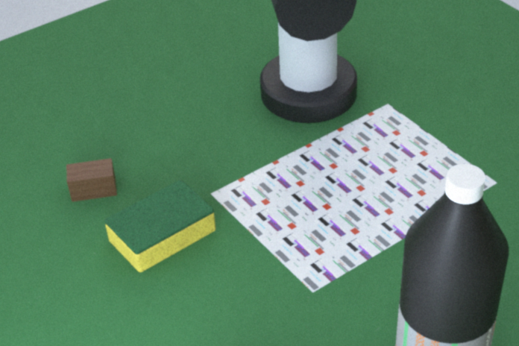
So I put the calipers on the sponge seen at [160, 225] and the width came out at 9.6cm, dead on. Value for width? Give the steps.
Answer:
True span ≈ 9.6 cm, as given
Answer: 9.6 cm
